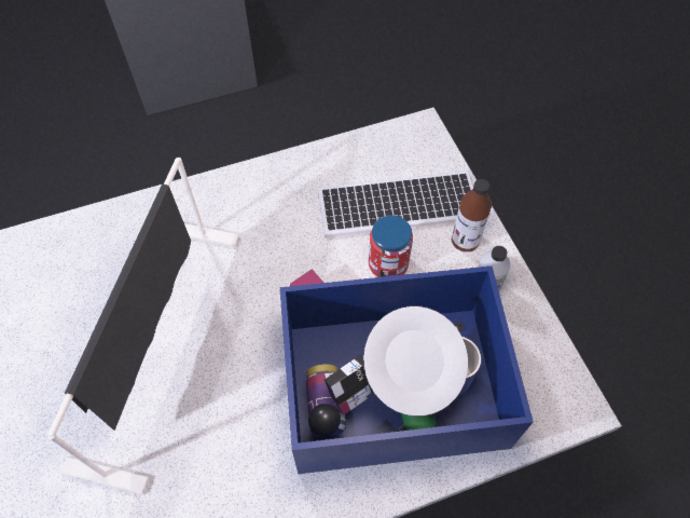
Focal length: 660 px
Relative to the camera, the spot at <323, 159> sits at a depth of 158.7 centimetres.
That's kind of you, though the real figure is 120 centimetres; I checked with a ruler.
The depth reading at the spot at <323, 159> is 120 centimetres.
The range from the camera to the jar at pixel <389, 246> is 99 centimetres.
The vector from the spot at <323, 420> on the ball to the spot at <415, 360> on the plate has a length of 15 centimetres.
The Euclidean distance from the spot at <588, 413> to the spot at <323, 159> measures 61.3 centimetres.
